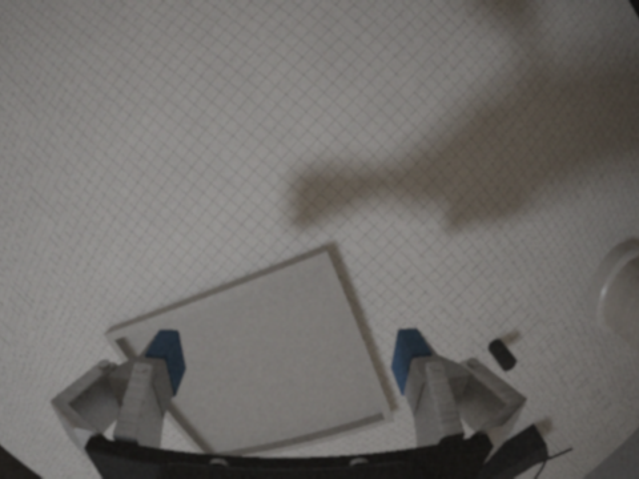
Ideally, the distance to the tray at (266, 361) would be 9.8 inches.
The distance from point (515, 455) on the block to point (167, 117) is 18.3 inches.
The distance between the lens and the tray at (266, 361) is 10 inches.
